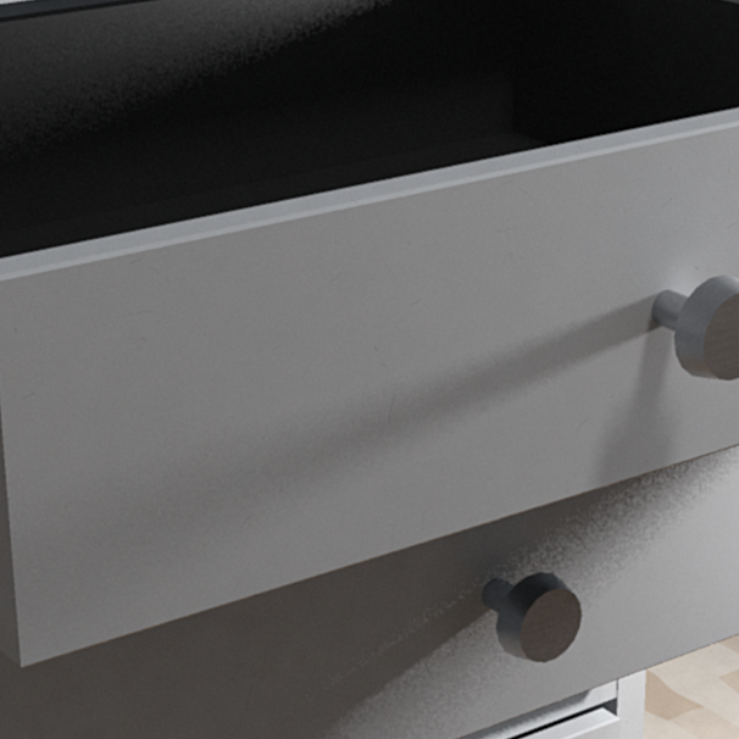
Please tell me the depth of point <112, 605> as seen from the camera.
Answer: ~54.1 cm
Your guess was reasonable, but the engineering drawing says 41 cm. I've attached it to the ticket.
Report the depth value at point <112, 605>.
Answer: 41 cm
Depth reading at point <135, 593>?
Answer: ~41.2 cm
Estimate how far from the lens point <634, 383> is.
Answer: ~46.9 cm
